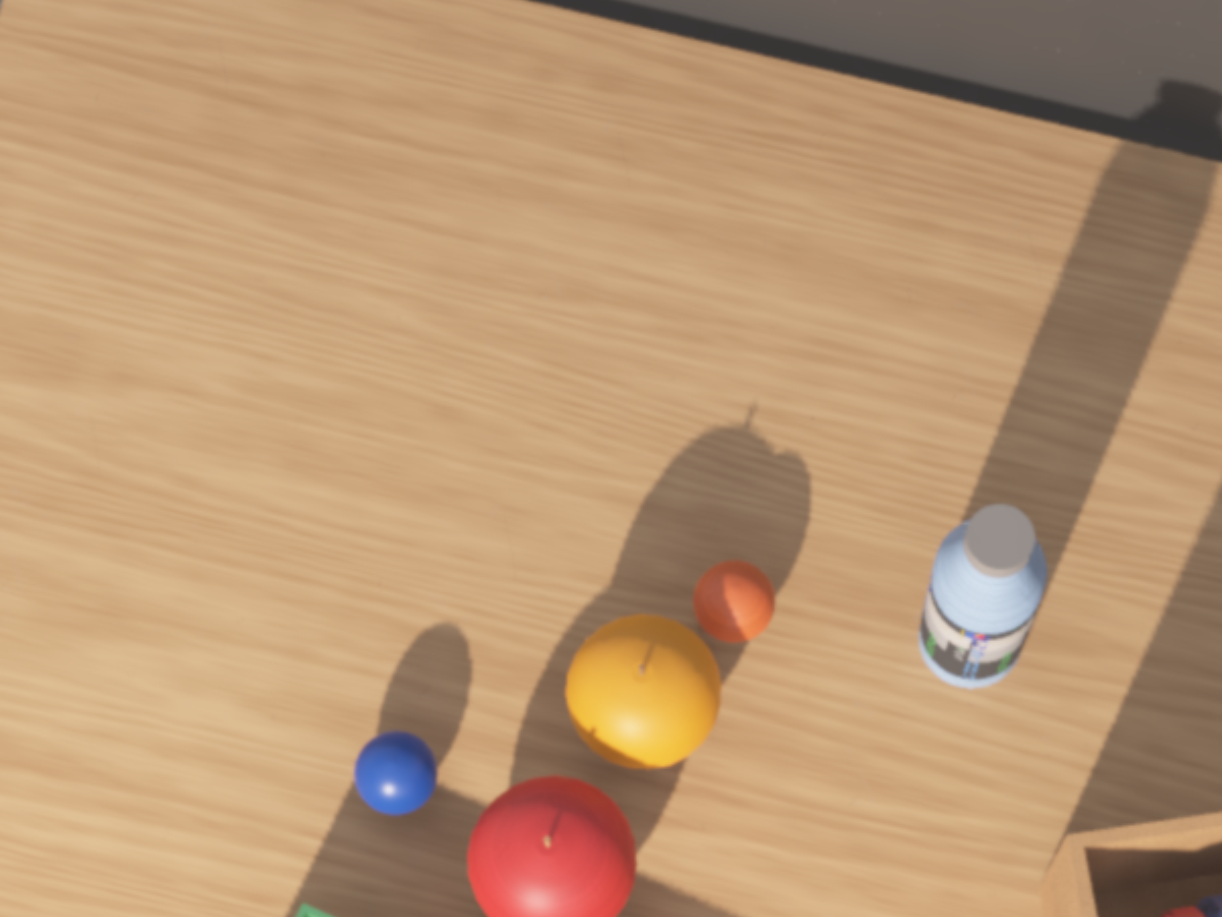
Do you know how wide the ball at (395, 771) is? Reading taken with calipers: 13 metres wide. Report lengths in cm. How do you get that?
13 metres can't be right, so I'll go by the picture.
Distance from the camera: about 137.8 cm
Endpoints: (366, 801), (424, 744)
Size in pixels = sqrt((424 - 366)^2 + (801 - 744)^2) = 81 px
Focal length: about 2930 px
Actual size = distance from the camera * size in pixels / focal length = 137.8 * 81 / 2930 = 3.8 cm
